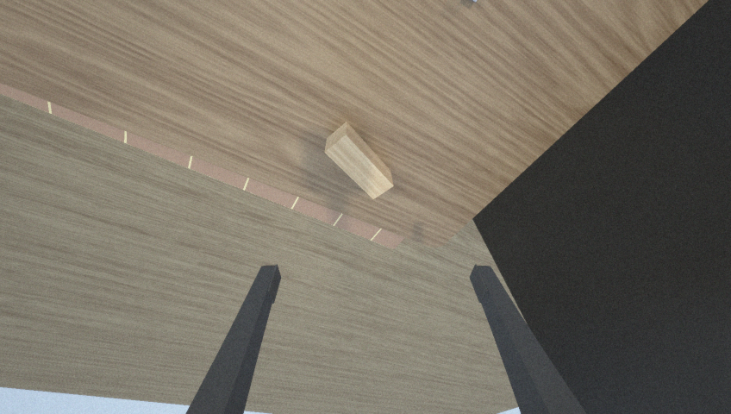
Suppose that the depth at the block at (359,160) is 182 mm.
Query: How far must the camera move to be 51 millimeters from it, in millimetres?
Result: 131 millimeters
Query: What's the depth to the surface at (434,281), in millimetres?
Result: 1454 millimeters
